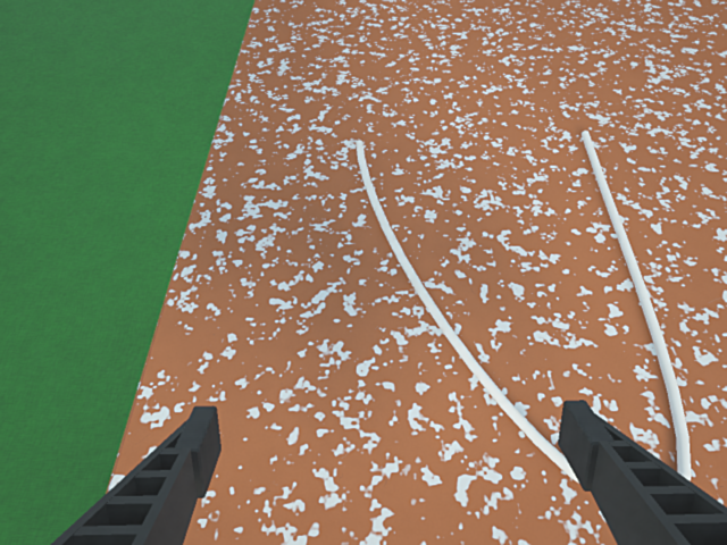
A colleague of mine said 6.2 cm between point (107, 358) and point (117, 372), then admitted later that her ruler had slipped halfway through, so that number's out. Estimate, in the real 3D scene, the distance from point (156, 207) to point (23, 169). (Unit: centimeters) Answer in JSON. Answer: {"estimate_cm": 42.8}
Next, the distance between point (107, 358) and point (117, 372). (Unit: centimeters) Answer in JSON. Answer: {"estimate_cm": 4.5}
